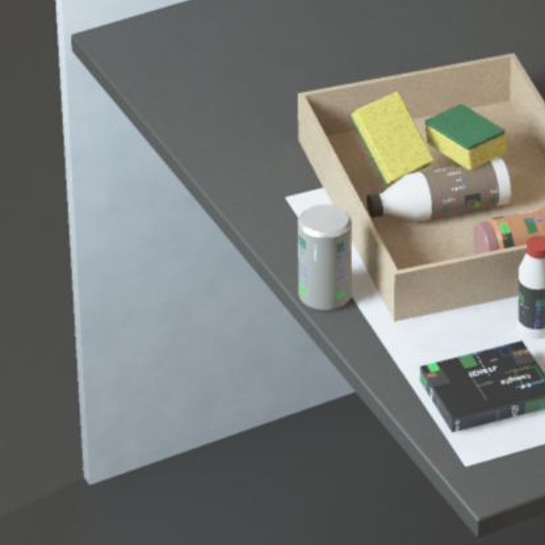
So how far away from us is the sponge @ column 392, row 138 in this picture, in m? 4.76
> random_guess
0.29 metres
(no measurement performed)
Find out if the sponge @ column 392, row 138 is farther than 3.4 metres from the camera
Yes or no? yes
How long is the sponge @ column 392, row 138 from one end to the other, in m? 0.1
